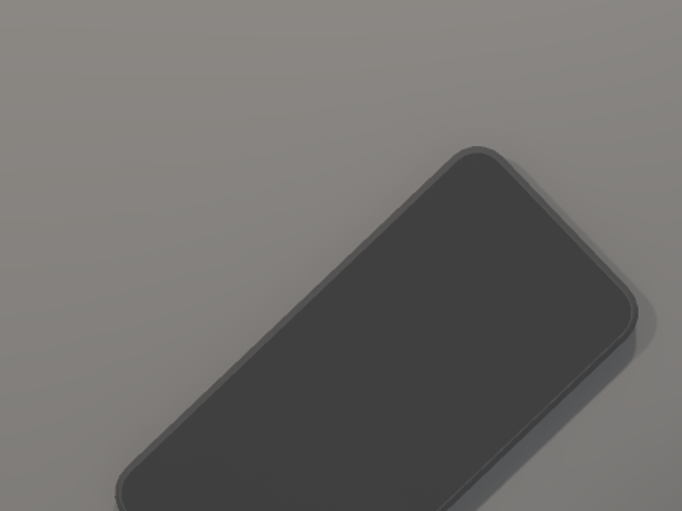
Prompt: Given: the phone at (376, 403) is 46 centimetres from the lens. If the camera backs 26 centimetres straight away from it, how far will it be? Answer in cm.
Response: 72

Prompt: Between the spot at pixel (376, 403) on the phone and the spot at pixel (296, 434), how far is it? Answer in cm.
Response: 2

